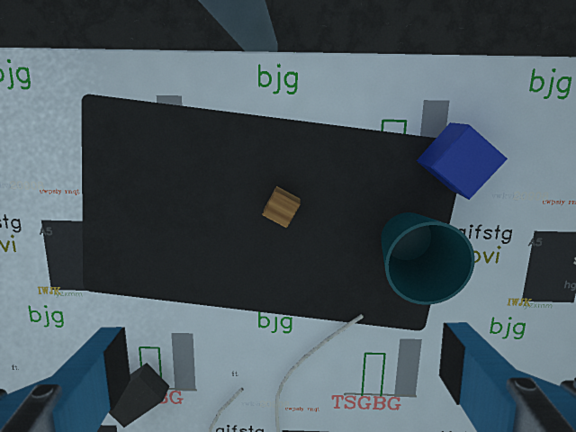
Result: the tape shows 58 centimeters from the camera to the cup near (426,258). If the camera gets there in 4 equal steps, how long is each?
14.5 centimeters

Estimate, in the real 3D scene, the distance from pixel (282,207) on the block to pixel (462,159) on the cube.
23.2 centimeters

